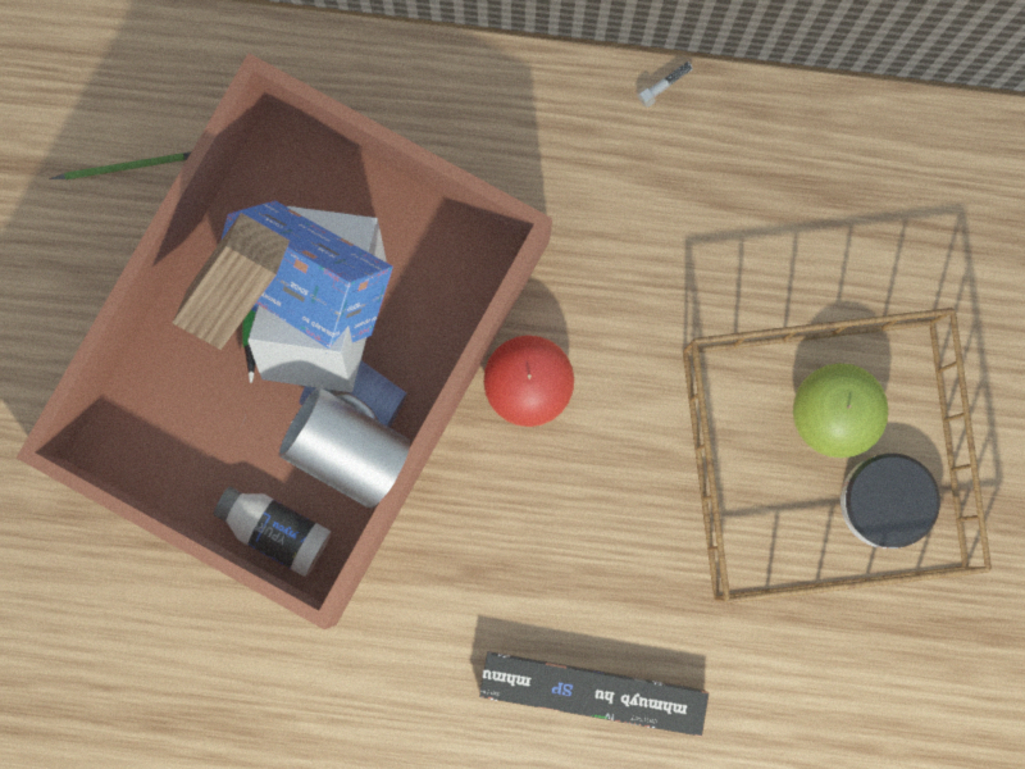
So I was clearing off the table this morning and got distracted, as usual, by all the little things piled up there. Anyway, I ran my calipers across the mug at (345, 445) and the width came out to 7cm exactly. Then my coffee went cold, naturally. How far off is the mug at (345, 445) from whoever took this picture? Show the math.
Physical size = 7.0 cm (your figure)
Opposite edges: (325, 482), (368, 407)
Size in the image = sqrt((368 - 325)^2 + (482 - 407)^2) = 86 px
Focal length ≈ 1990 px
Distance from the camera = focal length * physical size / size in the image = 1990 * 7.0 / 86 = 162.0 cm
